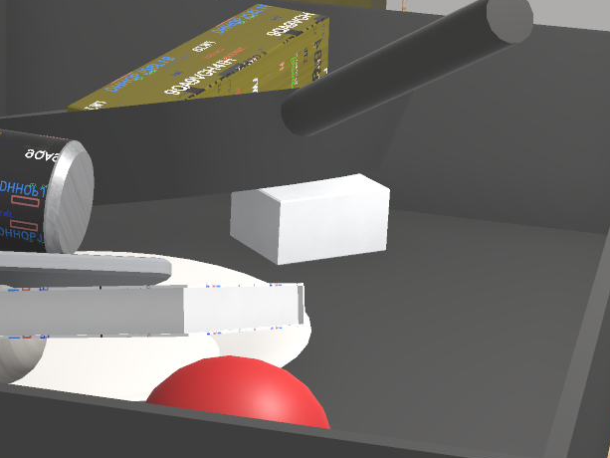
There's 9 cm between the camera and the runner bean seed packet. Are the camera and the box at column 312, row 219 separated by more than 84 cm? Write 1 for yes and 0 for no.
1
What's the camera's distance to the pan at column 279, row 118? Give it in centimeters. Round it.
91 cm
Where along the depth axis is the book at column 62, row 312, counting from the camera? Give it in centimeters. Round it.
66 cm
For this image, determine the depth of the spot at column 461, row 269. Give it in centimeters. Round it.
107 cm
